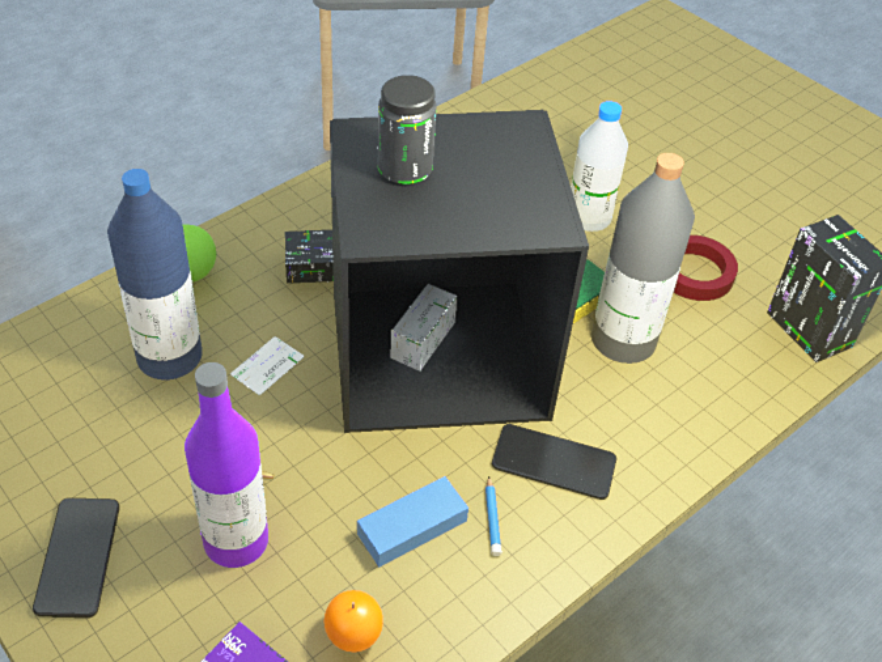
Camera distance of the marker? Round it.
I'd estimate 127 cm.
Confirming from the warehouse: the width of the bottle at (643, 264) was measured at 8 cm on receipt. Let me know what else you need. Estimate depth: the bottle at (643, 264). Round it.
125 cm from the camera.
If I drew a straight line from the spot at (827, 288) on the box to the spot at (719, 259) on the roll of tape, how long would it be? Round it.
19 cm
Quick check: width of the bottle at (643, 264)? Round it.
8 cm wide.
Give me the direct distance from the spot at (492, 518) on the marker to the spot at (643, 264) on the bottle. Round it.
I get 33 cm.
